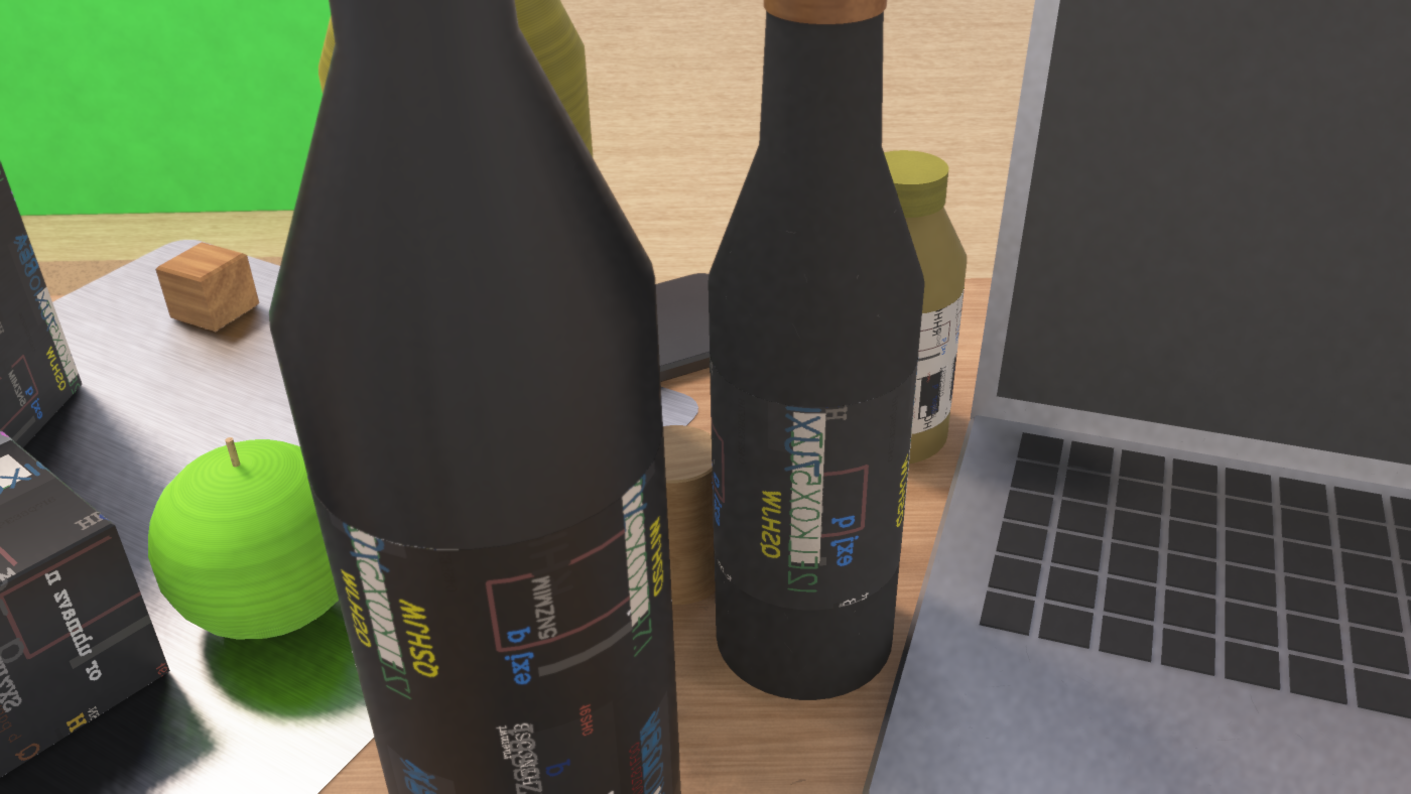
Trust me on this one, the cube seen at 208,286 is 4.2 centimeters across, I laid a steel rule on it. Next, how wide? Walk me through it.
Actual span = 4.2 cm, as given
There's nothing to calculate: the width is 4.2 cm.
